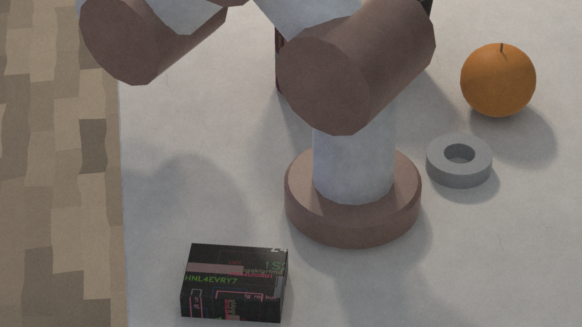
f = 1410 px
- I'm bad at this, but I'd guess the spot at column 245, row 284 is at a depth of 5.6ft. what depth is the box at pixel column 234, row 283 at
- Somewhere near 4.2ft.
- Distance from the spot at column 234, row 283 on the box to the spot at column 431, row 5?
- Roughly 1.4ft in a straight line.
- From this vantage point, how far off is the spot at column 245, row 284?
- Depth: 4.2ft.
